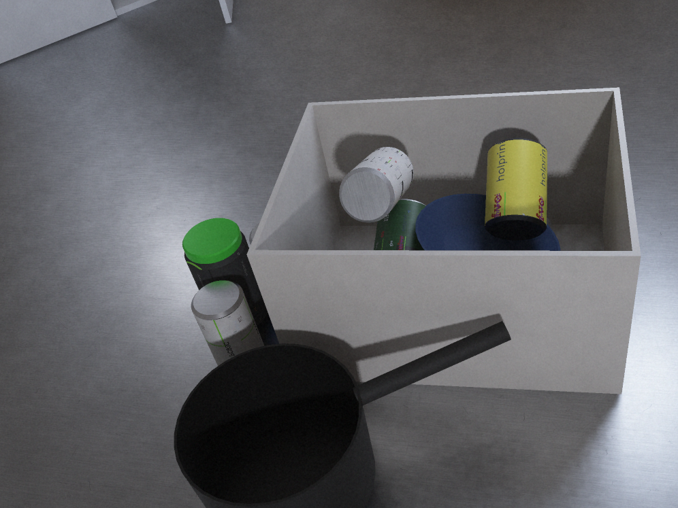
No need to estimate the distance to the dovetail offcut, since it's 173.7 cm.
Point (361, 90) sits 144 cm from the camera.
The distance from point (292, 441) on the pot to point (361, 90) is 79.1 cm.
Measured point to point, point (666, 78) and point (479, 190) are 49.2 cm apart.
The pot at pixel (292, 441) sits 87.1 cm from the camera.
